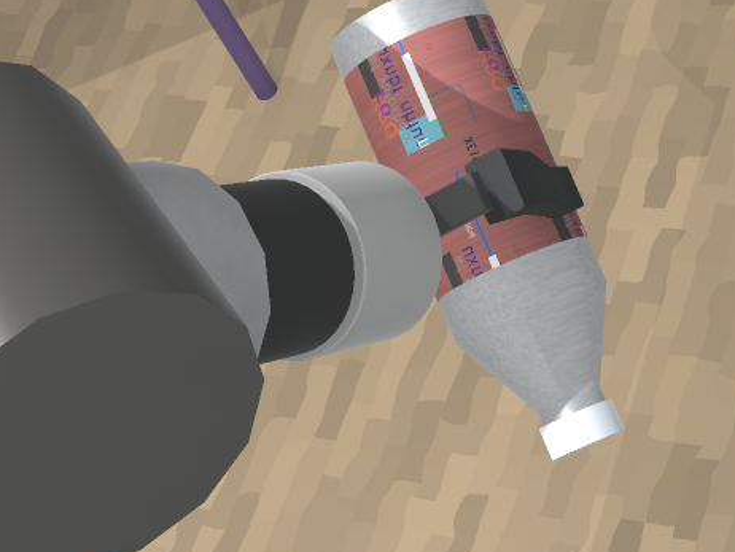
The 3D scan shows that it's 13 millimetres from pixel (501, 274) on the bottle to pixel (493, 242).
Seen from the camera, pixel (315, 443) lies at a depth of 2543 millimetres.
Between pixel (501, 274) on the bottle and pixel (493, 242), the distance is 13 millimetres.
